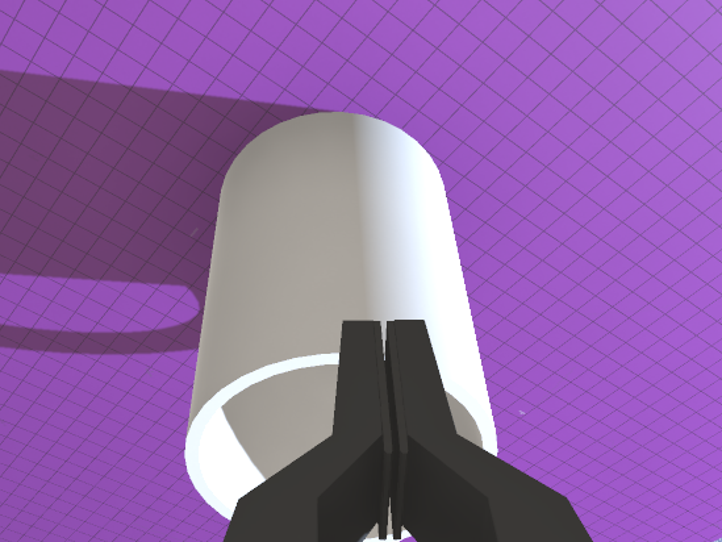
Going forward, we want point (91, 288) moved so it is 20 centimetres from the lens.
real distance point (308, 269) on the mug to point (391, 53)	7.2 centimetres
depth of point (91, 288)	26.9 centimetres
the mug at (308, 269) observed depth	18.2 centimetres
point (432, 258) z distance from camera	19.8 centimetres
